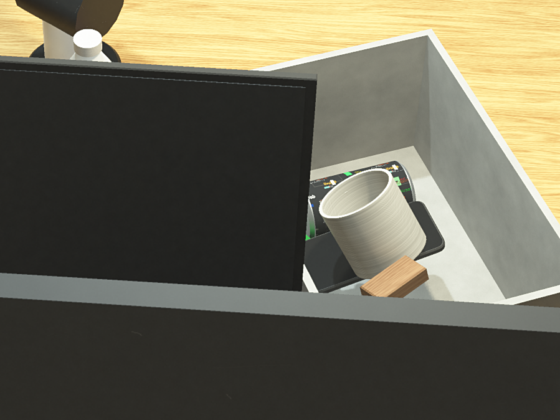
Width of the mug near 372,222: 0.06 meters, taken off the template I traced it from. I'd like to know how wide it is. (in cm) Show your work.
True size ~ 6.0 cm (given)
No estimate is needed, so the answer is 6.0 cm.
